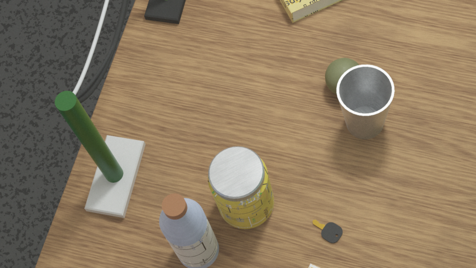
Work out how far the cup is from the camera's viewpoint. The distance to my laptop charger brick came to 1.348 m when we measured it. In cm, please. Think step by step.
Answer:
Real size ≈ 7.7 cm
Edges: (337, 92), (388, 109)
Apparent size = √((388 − 337)² + (109 − 92)²) = 54 px
Focal length ≈ 900 px
Distance = focal length × real size / apparent size = 900 × 7.7 / 54 = 128.3 cm
